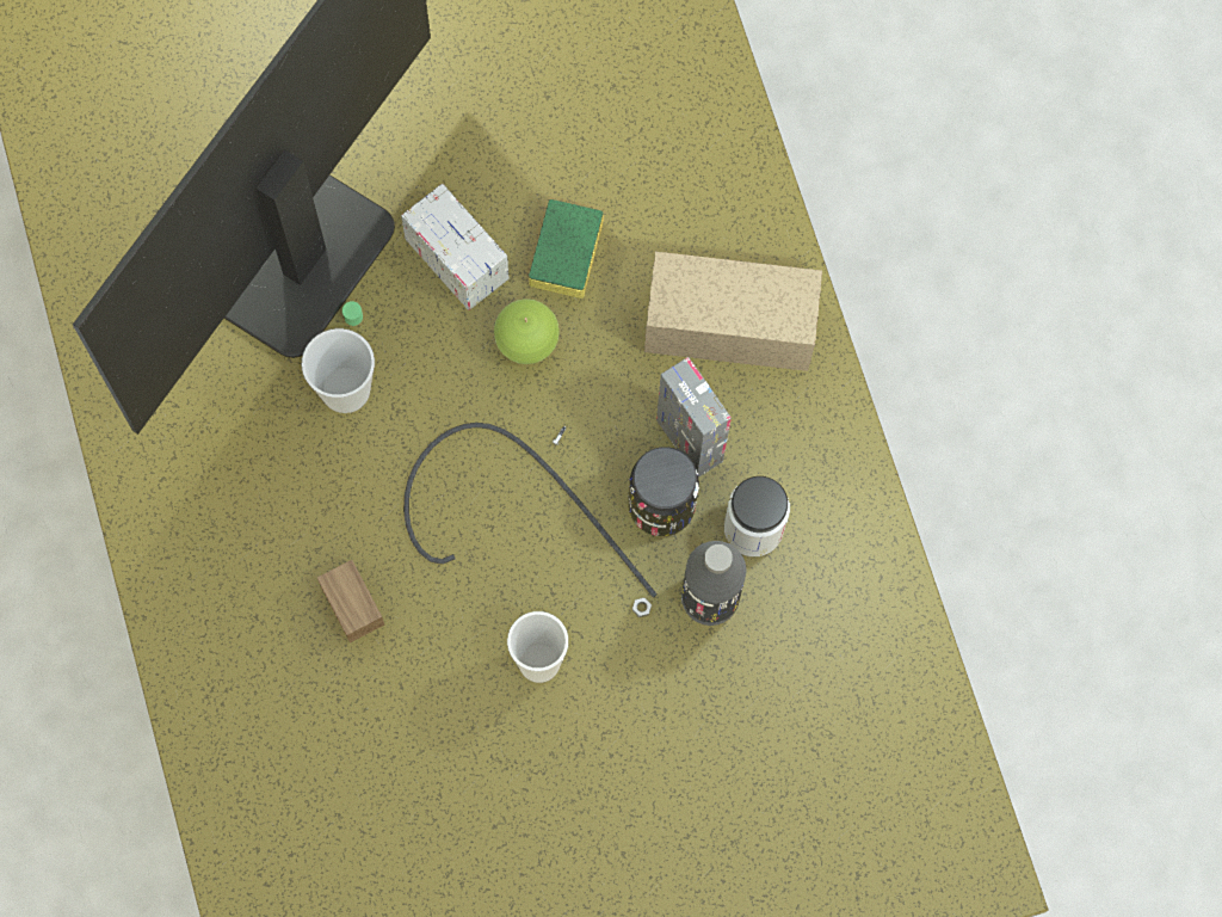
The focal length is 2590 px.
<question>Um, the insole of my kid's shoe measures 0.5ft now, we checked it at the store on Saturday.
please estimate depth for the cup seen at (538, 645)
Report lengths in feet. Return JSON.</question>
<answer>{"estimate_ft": 9.8}</answer>
